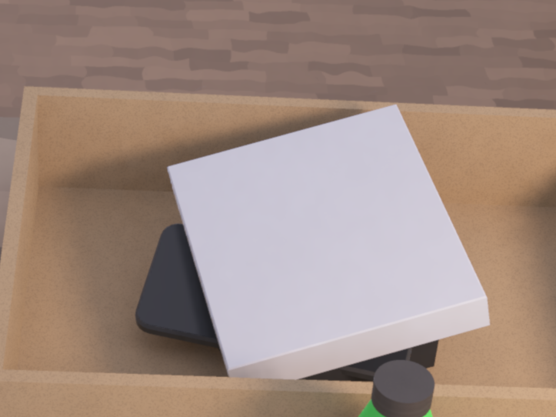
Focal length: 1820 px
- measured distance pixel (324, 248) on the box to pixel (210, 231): 7.1 cm
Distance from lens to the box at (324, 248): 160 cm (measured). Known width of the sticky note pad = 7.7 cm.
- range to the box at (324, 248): 160 cm
